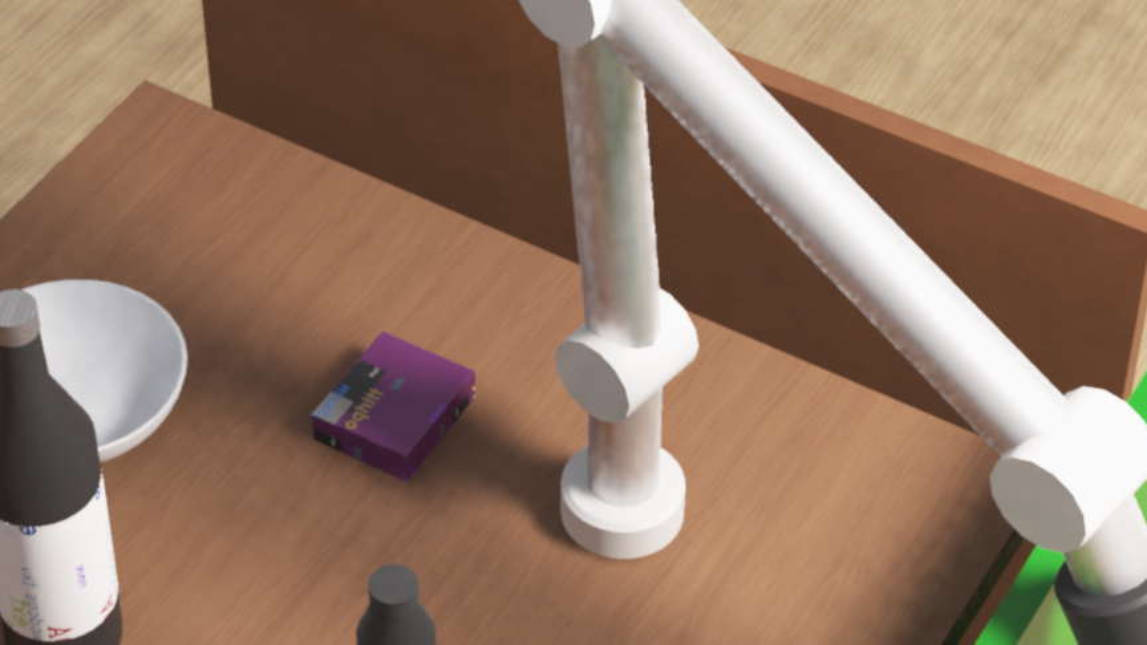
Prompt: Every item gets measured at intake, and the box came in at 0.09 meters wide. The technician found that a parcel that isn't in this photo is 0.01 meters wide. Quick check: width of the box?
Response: 0.09 meters.

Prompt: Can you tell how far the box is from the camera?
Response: Approximately 2.37 meters.

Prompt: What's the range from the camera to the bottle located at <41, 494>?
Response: Approximately 2.09 meters.

